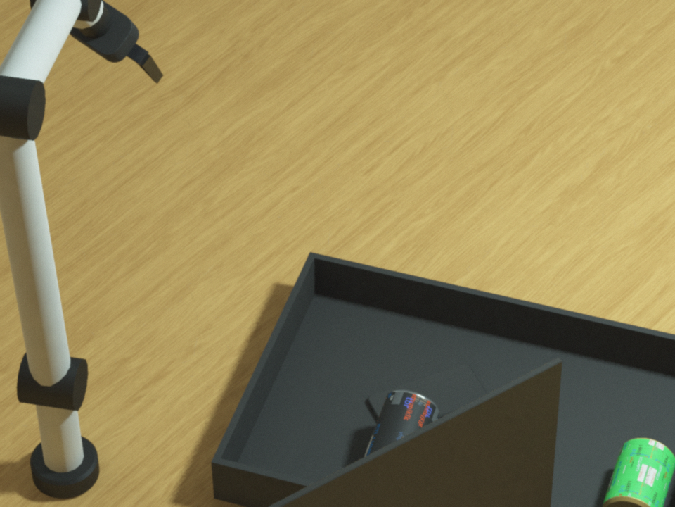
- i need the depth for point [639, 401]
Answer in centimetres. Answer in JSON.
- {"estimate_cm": 329}
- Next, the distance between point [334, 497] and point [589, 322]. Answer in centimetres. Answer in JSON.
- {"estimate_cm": 75}
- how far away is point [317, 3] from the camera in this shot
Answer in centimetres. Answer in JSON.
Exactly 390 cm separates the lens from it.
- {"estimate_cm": 390}
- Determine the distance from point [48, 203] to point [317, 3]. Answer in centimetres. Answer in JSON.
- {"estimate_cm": 60}
